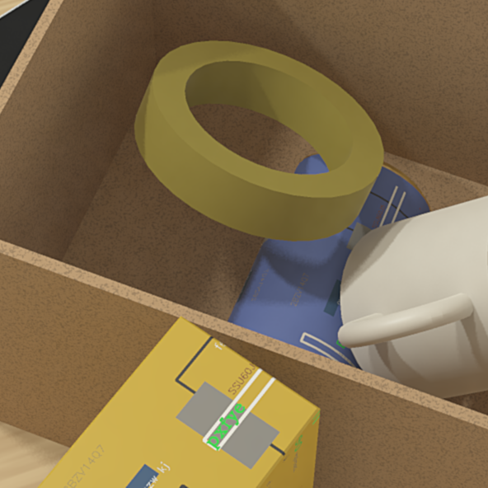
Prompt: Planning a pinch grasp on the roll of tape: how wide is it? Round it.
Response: 10 cm.

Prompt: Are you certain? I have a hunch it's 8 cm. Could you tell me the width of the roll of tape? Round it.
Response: 10 cm.

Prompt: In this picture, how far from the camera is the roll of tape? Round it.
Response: 78 cm.

